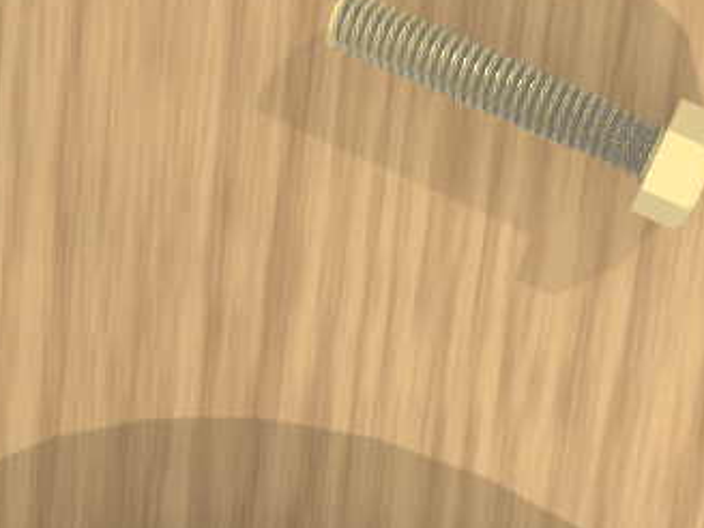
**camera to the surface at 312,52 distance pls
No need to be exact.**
~18 centimeters

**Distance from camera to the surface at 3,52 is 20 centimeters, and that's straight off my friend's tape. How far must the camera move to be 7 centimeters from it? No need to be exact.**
13 centimeters

